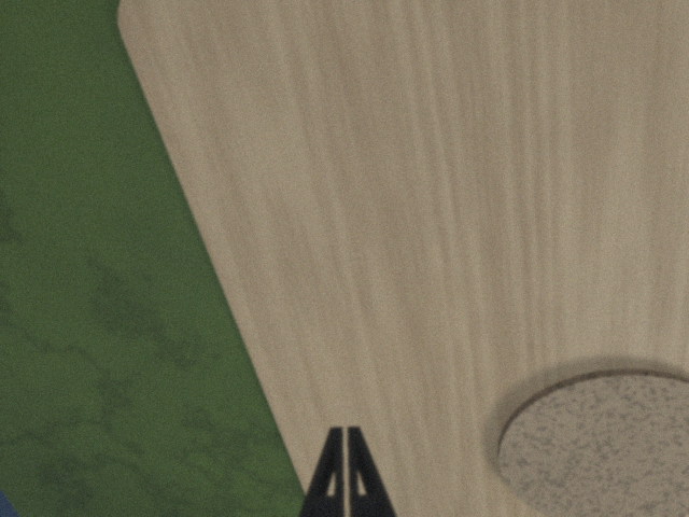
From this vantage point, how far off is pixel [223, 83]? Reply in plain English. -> I'd say 0.146 m.
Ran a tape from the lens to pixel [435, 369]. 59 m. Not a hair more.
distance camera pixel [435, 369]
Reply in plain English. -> 59 m can't be right. It looks like about 0.189 m.
